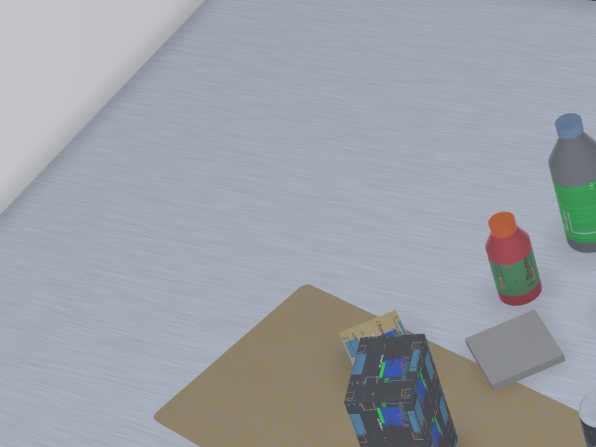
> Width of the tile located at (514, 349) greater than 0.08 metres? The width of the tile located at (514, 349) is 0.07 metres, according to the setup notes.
no
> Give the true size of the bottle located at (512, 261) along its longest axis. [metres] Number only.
0.09
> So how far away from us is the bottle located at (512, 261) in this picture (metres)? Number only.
1.64
